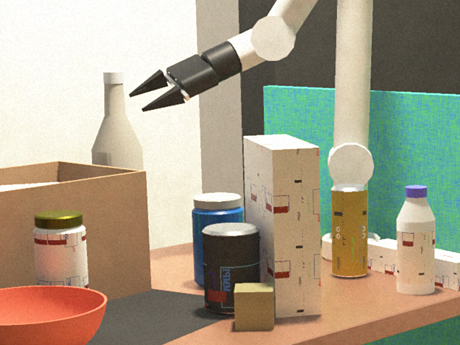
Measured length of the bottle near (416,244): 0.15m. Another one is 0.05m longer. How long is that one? 0.2m
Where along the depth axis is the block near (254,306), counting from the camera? 1.42m
